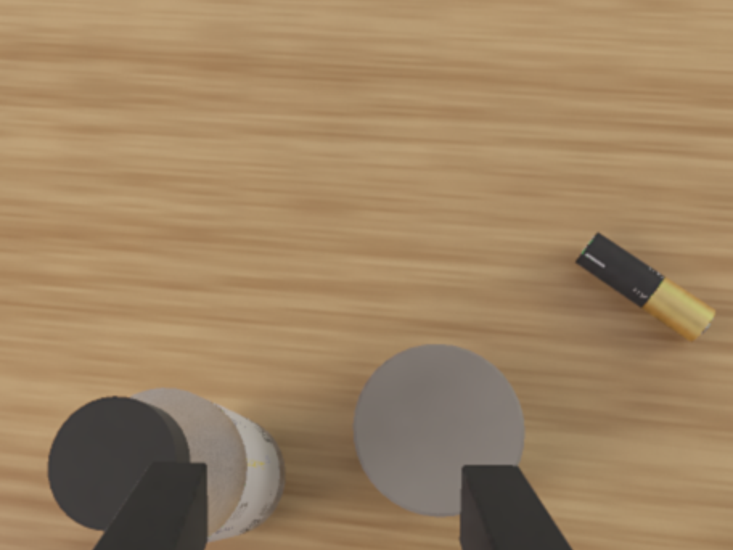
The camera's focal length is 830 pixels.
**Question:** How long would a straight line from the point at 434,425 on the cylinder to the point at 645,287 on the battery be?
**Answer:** 0.104 m

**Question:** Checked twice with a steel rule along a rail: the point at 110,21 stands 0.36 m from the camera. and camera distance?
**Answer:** 0.36 m

